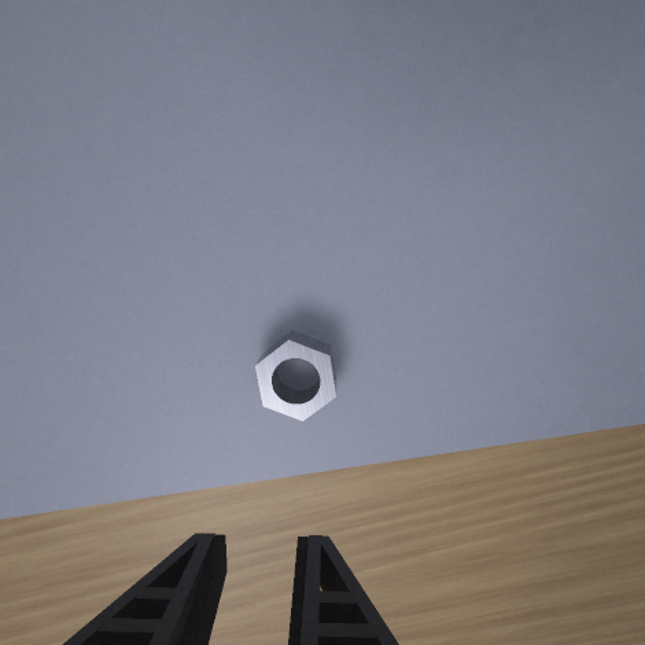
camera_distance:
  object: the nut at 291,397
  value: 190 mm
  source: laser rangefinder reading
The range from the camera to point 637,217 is 179 mm.
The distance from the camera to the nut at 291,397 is 190 mm.
